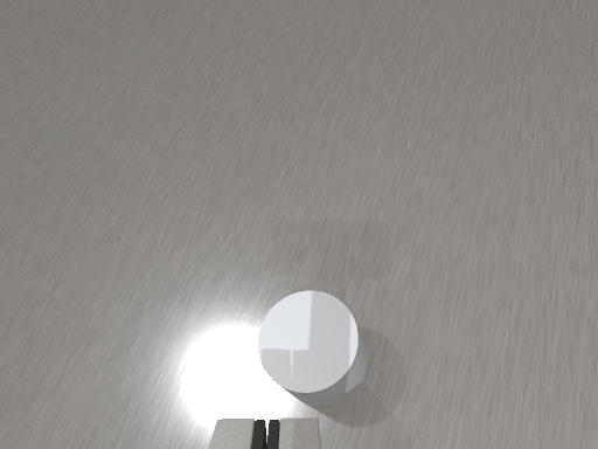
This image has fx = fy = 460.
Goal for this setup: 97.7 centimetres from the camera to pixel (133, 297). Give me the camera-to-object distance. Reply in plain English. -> Pixel (133, 297) has a depth from the camera of 23.8 centimetres.
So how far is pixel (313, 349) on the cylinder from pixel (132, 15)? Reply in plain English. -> A straight line from pixel (313, 349) on the cylinder to pixel (132, 15) would be 32.8 centimetres long.
